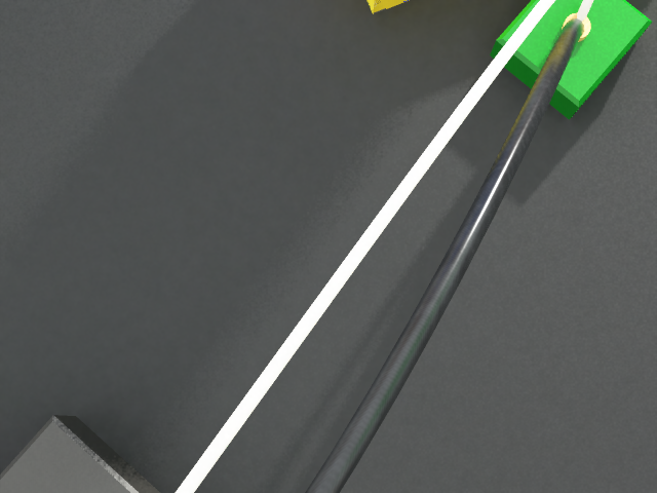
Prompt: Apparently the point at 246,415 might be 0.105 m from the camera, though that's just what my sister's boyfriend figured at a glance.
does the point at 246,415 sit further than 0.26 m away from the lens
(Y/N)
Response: Y

